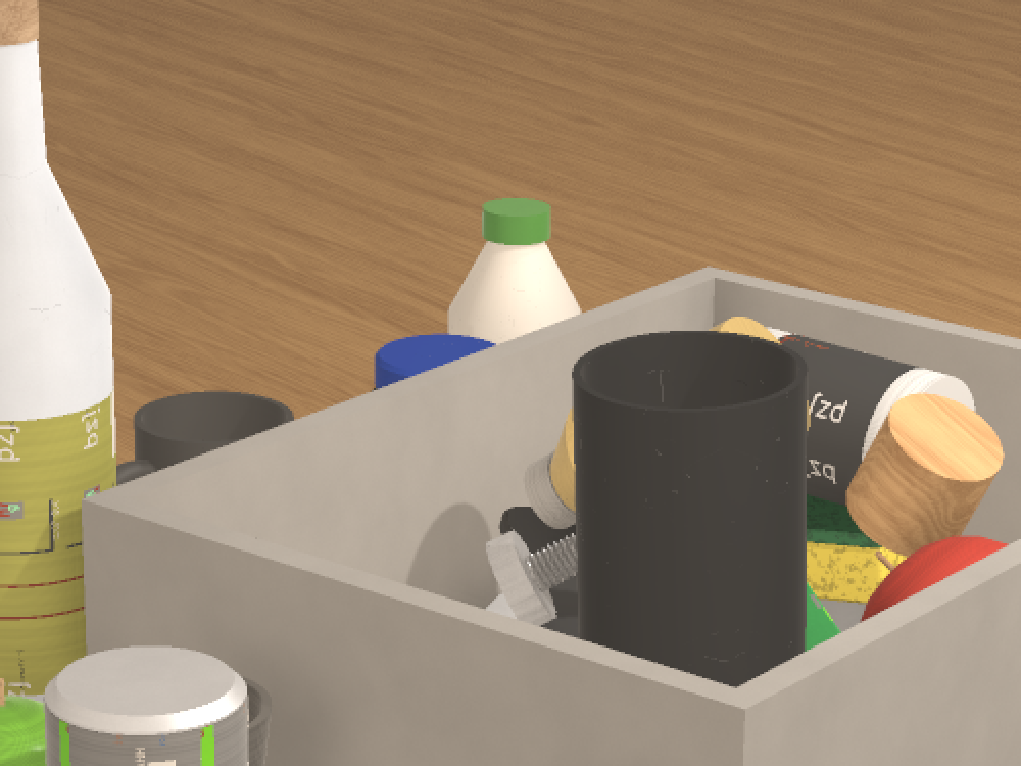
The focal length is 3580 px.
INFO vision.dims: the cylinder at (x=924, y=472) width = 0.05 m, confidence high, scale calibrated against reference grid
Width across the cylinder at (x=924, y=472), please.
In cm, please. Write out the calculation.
Real span ≈ 5.0 cm (as stated)
There's nothing to calculate: the width is 5.0 cm.
